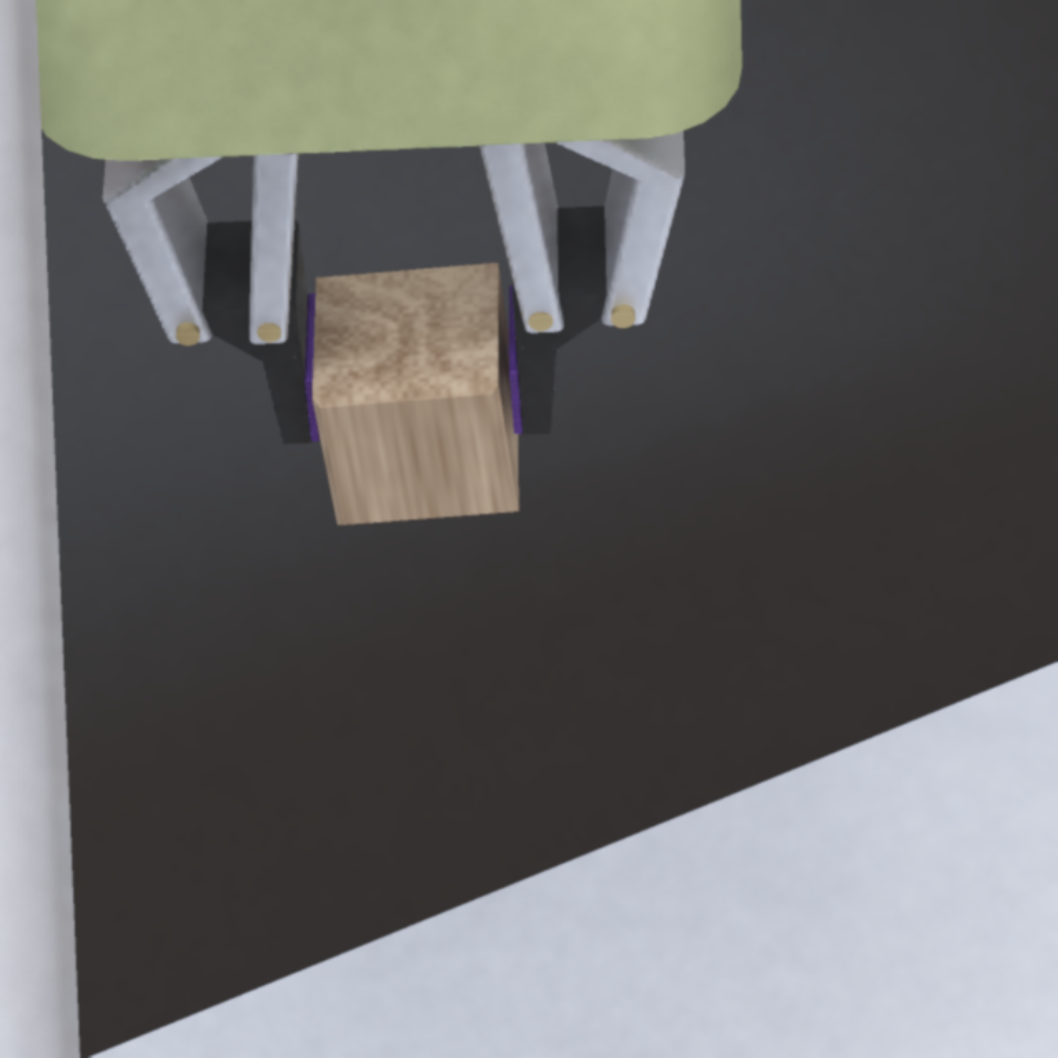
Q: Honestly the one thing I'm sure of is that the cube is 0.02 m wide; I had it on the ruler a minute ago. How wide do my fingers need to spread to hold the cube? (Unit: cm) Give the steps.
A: Physical span ≈ 2.0 cm (from the question)
There's nothing to calculate: the width is 2.0 cm.
